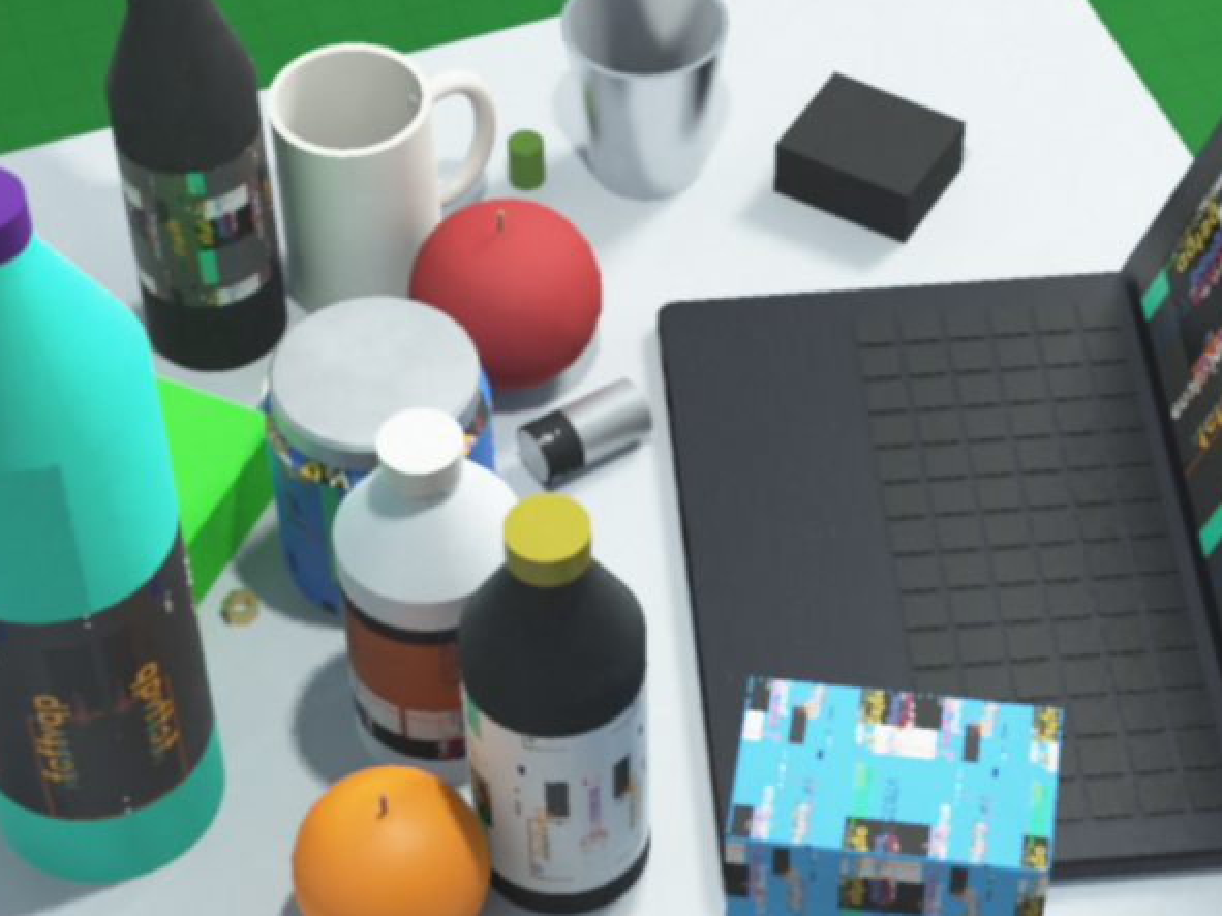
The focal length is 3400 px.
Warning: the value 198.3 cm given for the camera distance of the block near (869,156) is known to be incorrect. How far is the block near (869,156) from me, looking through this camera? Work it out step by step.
Real size ≈ 7.4 cm
Endpoints: (790, 124), (948, 187)
Apparent size = √((948 − 790)² + (187 − 124)²) = 170 px
Depth = focal length × real size / apparent size = 3400 × 7.4 / 170 = 148.0 cm
